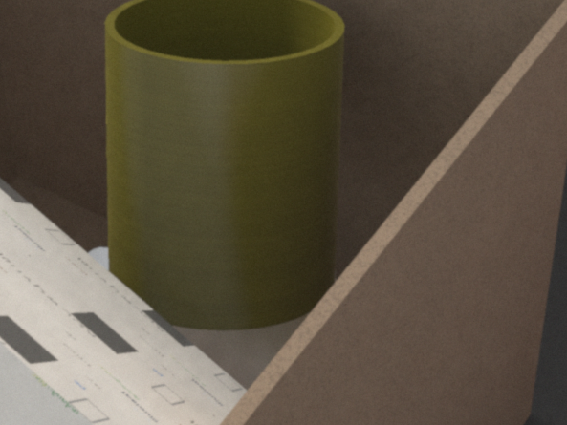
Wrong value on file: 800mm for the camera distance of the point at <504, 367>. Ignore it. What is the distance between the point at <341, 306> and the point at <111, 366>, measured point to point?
Somewhere around 64mm.

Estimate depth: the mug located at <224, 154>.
Depth: 591mm.

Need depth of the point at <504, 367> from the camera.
Around 688mm.

